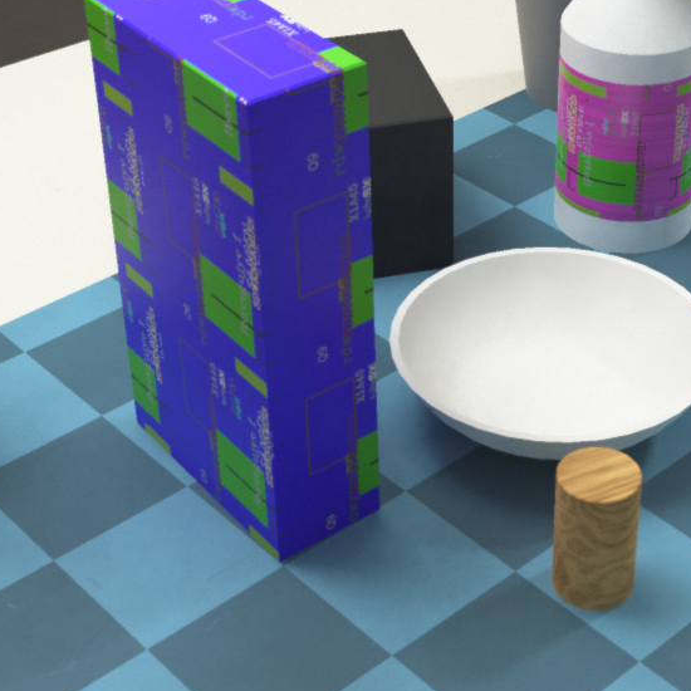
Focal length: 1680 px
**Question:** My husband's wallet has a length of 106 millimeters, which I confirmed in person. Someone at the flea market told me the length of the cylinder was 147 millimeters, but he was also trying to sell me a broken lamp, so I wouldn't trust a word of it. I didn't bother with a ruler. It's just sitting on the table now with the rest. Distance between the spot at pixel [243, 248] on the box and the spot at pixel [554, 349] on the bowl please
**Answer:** 180 millimeters

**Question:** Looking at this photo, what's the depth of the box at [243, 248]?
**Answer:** 475 millimeters

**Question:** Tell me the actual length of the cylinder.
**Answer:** 50 millimeters

